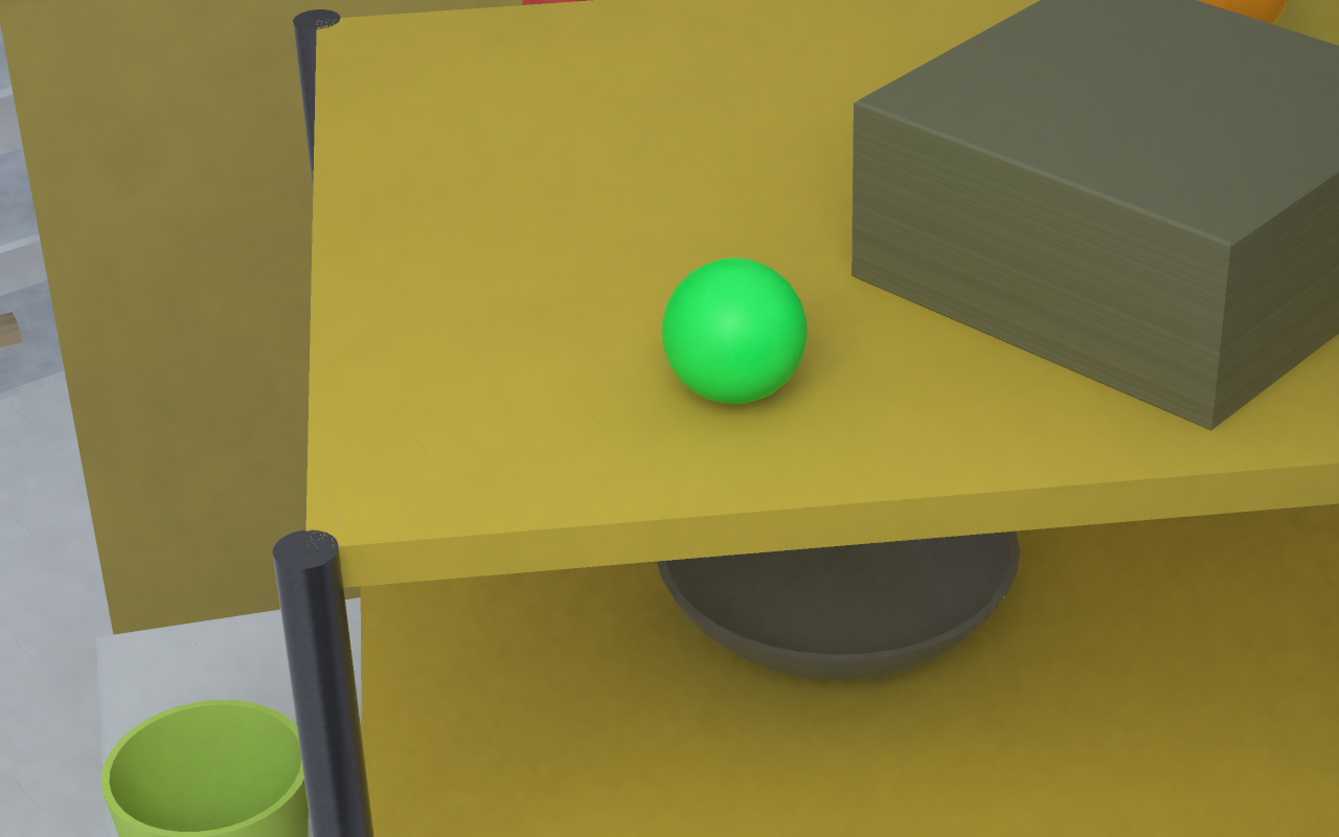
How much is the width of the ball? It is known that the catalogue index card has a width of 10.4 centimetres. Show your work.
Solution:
Depth ≈ 71.3 cm
Edges: (665, 308), (802, 353)
Size in the image = √((802 − 665)² + (353 − 308)²) = 144 px
Focal length ≈ 2640 px
True size = depth × size in the image ÷ focal length = 71.3 × 144 ÷ 2640 = 3.9 cm
